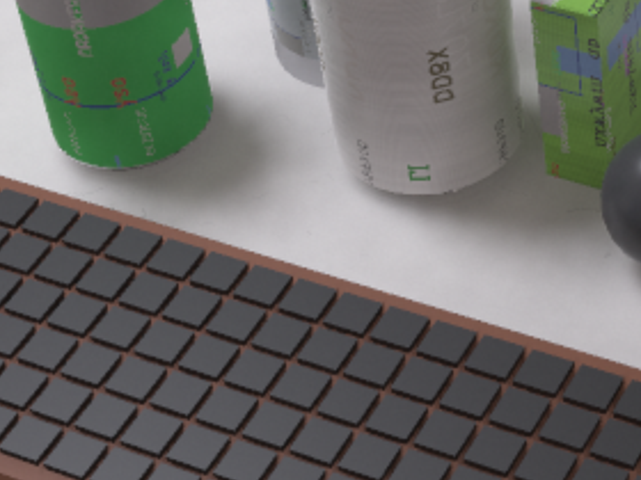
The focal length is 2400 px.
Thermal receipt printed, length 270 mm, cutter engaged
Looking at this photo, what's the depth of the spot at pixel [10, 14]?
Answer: 1045 mm
